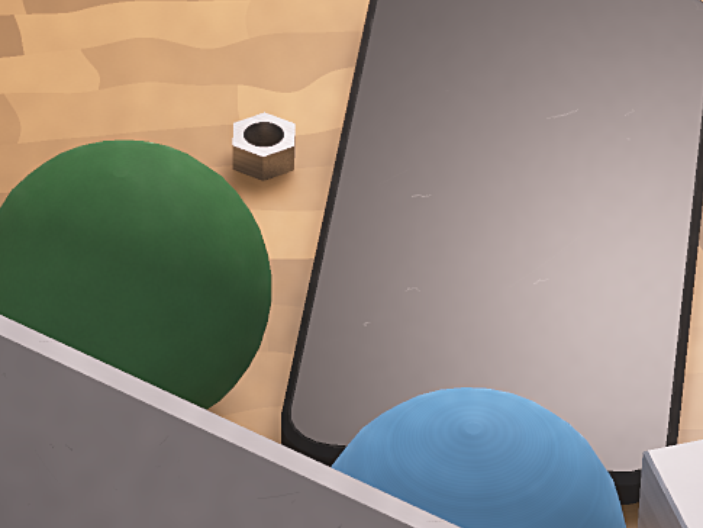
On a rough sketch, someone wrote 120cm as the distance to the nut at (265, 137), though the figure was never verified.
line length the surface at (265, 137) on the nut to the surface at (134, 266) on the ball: 11.1cm
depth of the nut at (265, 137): 90.4cm
